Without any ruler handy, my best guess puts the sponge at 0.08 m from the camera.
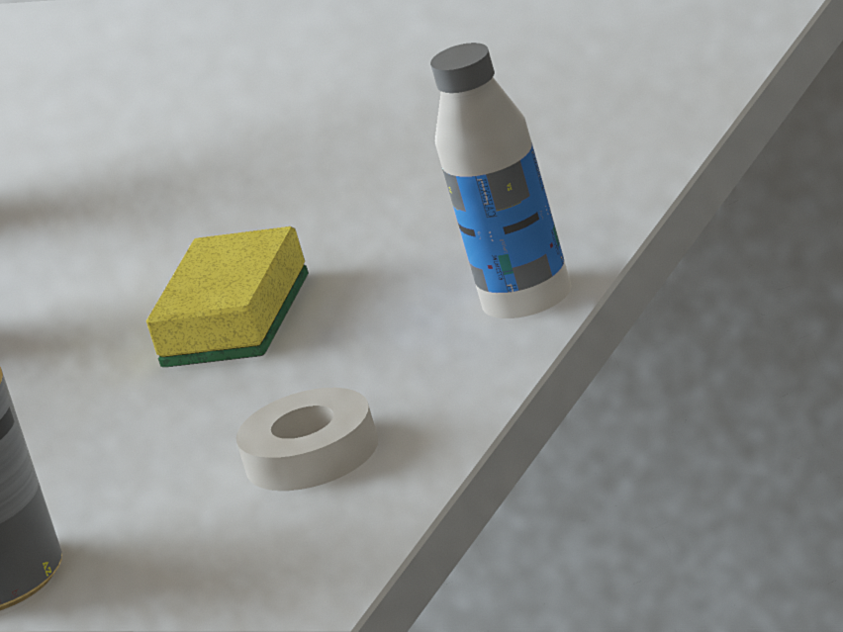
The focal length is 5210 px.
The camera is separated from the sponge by 2.68 m.
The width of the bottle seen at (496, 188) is 0.05 m.
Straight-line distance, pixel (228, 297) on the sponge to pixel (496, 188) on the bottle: 0.16 m.
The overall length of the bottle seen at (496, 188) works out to 0.14 m.
